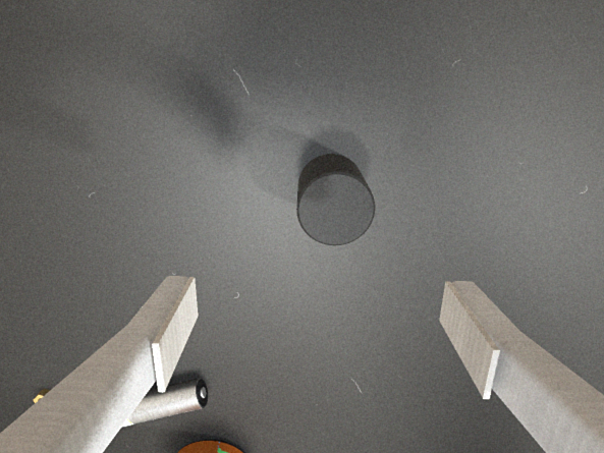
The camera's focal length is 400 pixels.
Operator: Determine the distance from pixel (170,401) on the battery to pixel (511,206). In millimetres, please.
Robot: ~261 millimetres
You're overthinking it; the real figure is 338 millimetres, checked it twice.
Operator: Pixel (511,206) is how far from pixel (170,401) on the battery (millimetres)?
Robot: 338 millimetres
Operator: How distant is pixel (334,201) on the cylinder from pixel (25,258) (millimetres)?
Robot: ~273 millimetres
